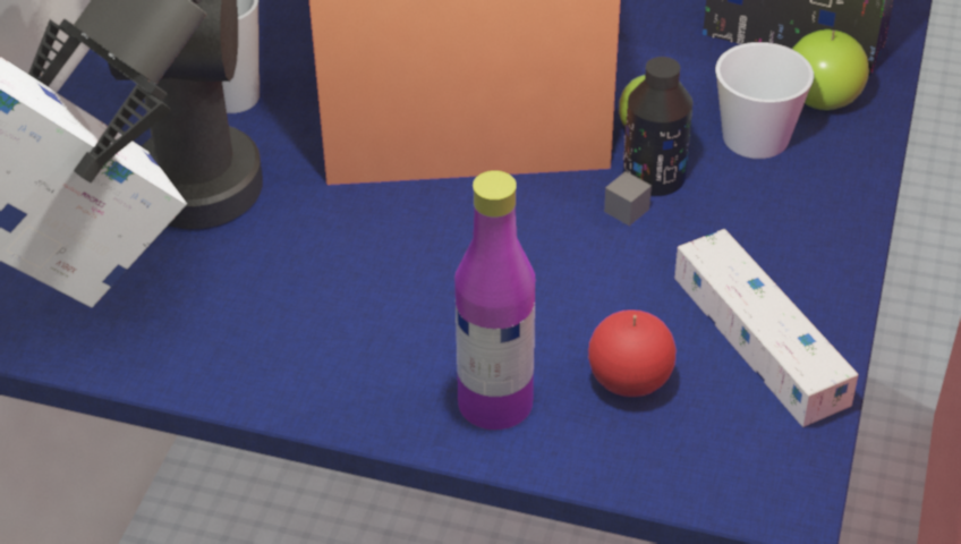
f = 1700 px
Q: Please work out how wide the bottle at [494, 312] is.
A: 6 cm
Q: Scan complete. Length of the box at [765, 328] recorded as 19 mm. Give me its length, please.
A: That 19 mm doesn't fit this picture. I'd estimate 19 cm.
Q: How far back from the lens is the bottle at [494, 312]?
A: 125 cm
